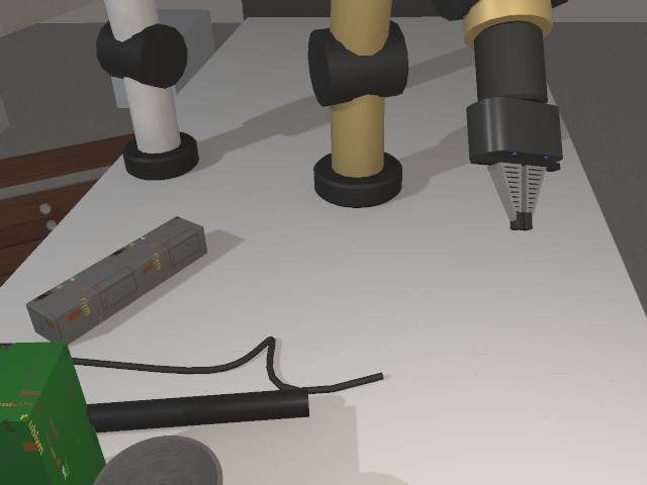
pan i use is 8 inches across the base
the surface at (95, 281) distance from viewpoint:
27.6 inches
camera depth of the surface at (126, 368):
25.1 inches
